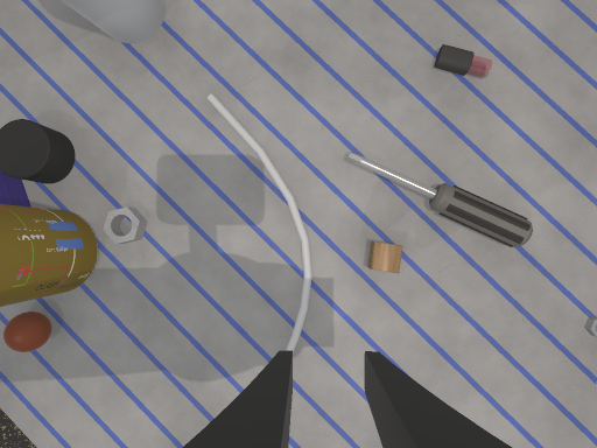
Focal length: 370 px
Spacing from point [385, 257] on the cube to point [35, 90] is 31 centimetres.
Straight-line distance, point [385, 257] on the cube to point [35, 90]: 31 centimetres.
